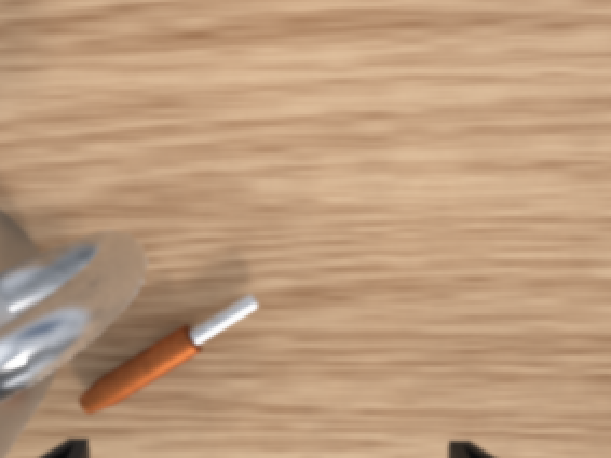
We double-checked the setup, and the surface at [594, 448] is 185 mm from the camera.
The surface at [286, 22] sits 161 mm from the camera.
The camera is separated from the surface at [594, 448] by 185 mm.
